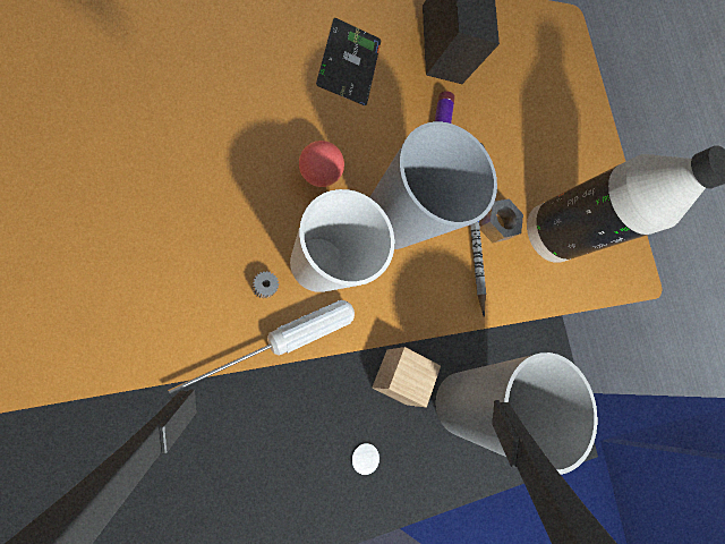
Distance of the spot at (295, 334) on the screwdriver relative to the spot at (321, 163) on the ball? 6 inches
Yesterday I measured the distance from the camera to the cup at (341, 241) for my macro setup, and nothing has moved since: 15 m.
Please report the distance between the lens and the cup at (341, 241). That 15 m doesn't fit this picture. I'd estimate 15 inches.
